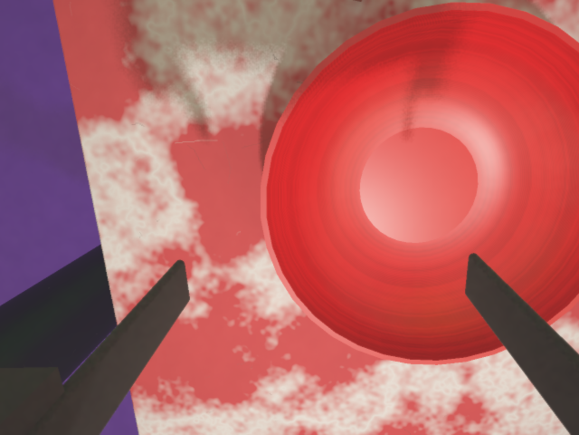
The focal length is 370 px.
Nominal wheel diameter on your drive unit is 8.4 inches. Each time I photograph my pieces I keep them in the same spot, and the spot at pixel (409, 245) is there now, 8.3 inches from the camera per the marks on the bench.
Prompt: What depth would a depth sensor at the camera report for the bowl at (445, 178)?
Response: 7.8 inches.

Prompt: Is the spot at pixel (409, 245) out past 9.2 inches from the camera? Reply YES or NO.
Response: NO.

